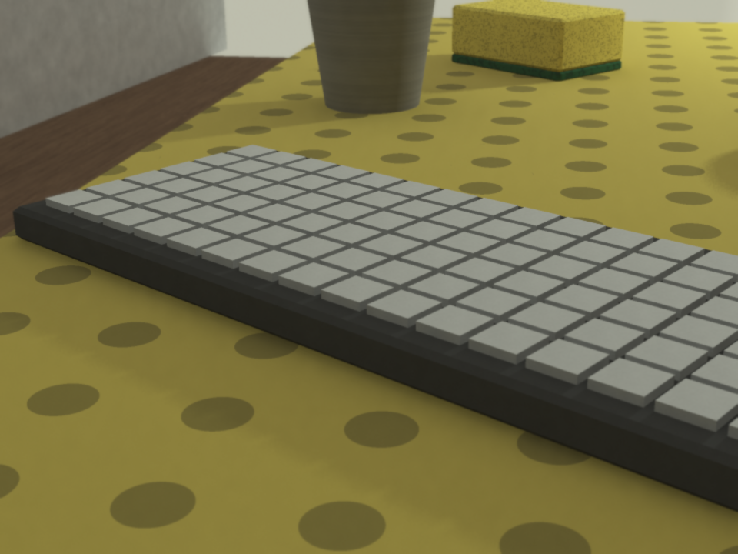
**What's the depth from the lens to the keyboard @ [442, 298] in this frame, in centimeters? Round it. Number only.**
33

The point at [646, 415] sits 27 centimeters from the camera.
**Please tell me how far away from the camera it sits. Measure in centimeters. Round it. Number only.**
27

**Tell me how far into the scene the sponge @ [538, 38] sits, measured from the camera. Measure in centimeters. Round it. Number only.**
74

